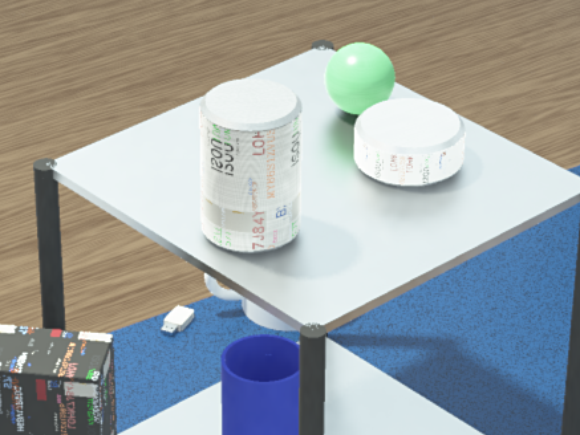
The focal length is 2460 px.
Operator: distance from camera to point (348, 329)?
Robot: roughly 7 ft
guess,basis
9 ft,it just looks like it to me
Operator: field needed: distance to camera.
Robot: roughly 7 ft
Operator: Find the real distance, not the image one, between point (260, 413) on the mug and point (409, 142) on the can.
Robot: roughly 1 ft
